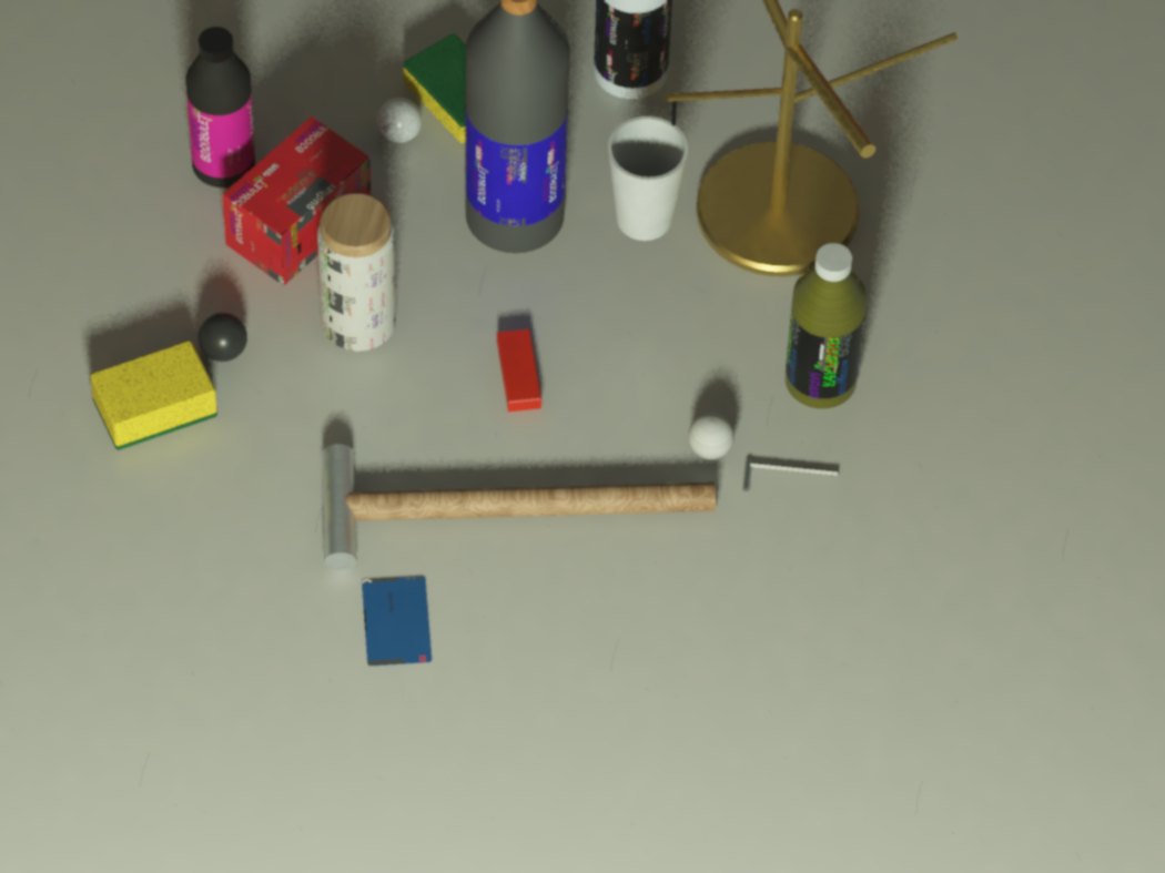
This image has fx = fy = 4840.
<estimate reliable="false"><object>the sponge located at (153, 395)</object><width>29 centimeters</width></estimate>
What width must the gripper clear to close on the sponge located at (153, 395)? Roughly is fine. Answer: 7 centimeters
